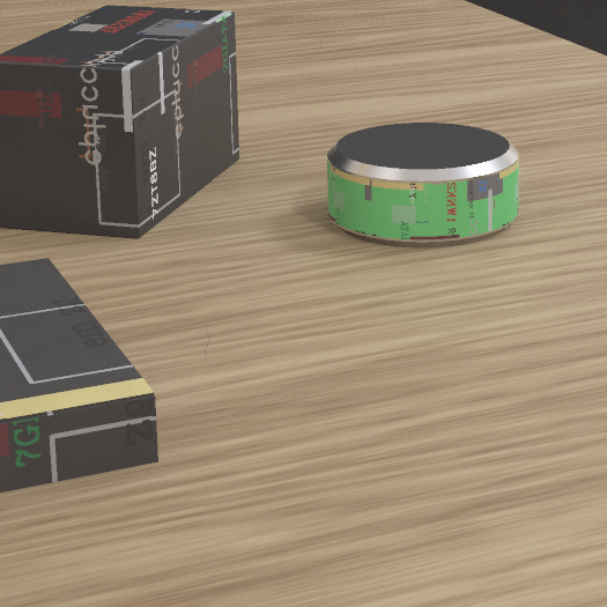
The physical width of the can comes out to 83 mm.
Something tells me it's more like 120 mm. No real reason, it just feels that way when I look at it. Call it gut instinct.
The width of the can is 83 mm.
